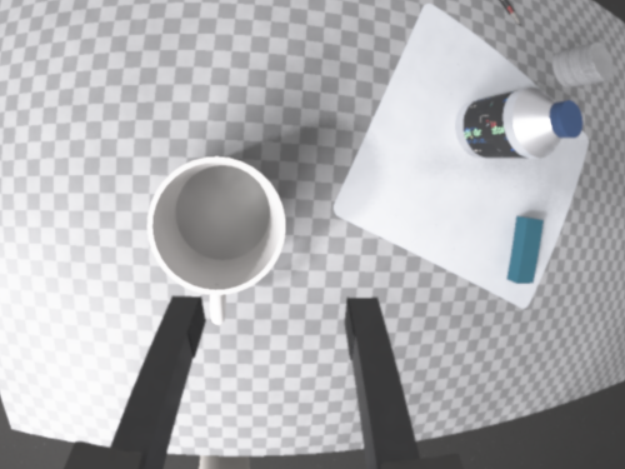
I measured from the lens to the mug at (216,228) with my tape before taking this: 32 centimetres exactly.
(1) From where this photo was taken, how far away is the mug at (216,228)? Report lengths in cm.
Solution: 32
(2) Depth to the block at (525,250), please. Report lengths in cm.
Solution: 37.1
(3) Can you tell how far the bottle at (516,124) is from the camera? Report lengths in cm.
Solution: 26.1
